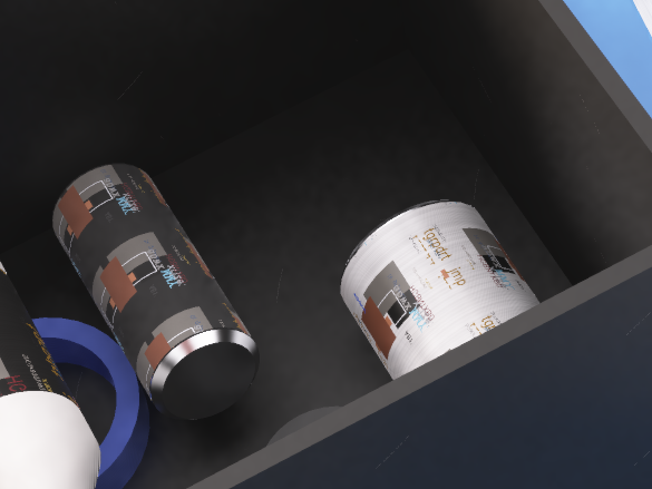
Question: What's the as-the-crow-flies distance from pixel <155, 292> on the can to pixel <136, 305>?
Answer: Around 1.1 centimeters, point to point.

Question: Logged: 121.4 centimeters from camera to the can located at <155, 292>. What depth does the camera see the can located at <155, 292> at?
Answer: Based on your figure, 121.4 centimeters.

